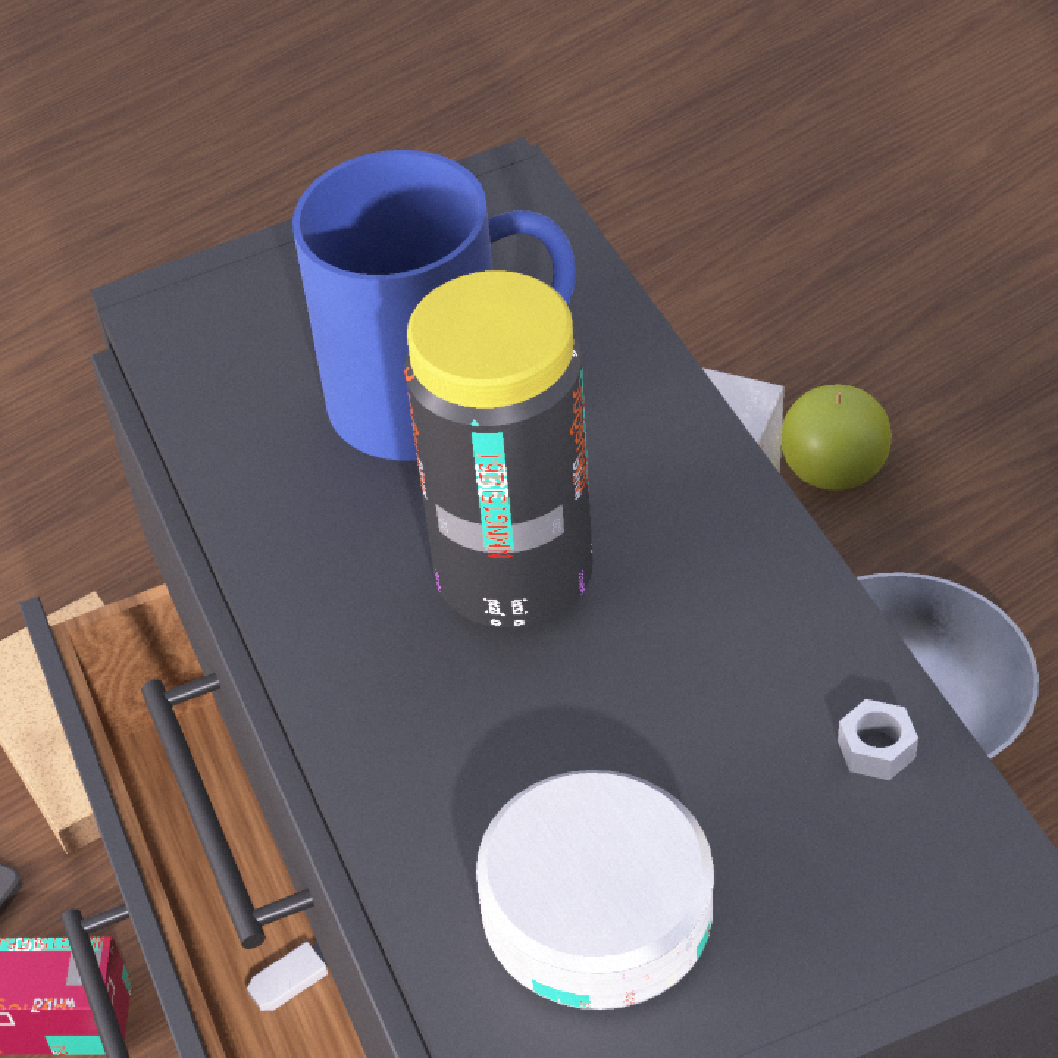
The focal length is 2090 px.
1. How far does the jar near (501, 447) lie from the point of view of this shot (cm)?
78.5cm.
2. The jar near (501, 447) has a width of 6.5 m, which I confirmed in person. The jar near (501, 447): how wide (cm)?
Roughly 6.5cm. The 6.5 m figure must have the wrong number or unit.
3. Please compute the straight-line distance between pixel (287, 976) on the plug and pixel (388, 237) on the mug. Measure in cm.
41.4cm.
